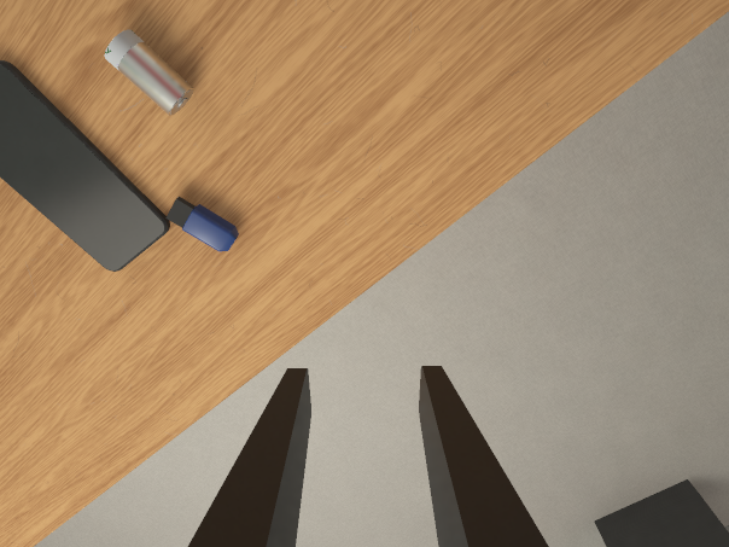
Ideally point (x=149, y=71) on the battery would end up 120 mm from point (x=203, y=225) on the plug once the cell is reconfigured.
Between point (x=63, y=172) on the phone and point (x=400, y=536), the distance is 1973 mm.
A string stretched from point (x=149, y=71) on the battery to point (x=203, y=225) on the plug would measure 112 mm.
